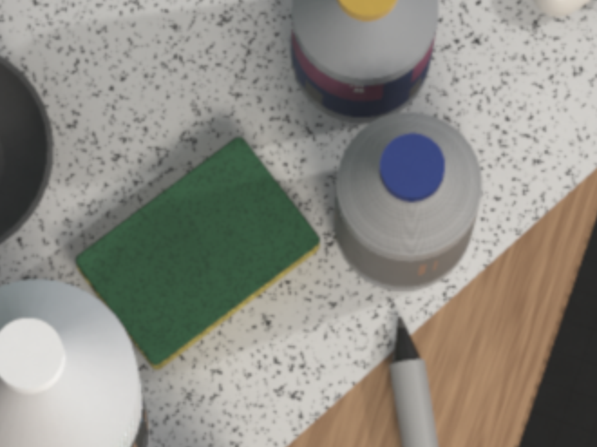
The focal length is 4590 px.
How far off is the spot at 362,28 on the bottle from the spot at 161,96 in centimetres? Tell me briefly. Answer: Straight line: 17 cm.
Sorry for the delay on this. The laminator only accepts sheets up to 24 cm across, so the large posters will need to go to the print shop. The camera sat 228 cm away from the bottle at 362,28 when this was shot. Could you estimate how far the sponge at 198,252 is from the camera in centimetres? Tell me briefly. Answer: 238 cm from the camera.
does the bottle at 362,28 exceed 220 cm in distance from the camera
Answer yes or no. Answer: yes
